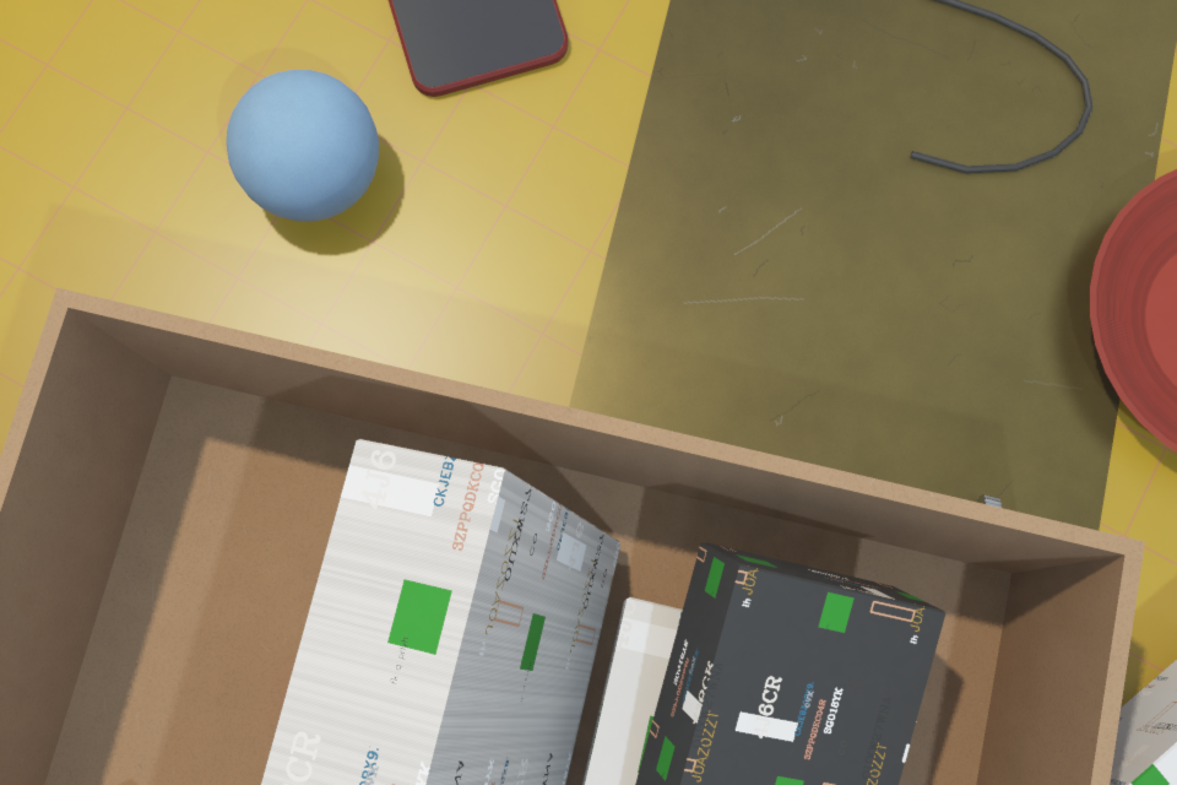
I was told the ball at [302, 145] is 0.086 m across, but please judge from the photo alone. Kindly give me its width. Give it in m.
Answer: 0.064
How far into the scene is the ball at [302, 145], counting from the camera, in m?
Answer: 0.525
